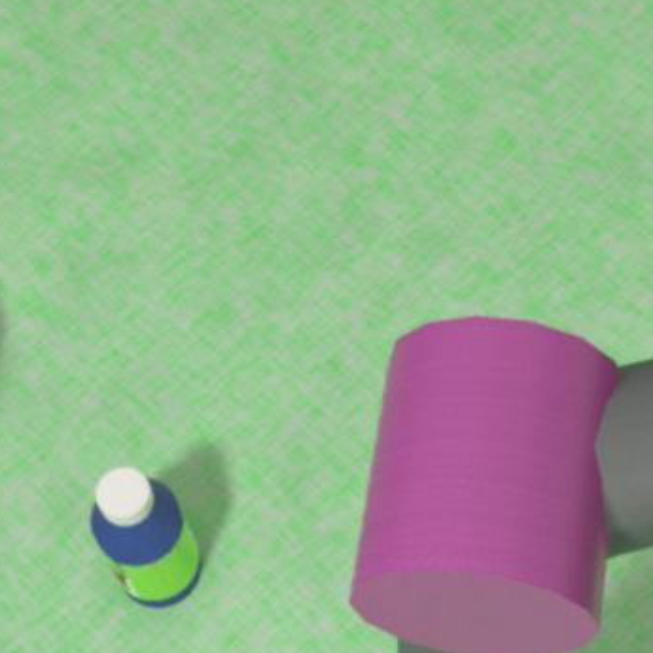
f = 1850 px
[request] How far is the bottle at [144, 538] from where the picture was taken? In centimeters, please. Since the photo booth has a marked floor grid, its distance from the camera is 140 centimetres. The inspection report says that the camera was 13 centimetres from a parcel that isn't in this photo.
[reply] 140
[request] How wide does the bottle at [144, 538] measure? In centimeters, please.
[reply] 6.7
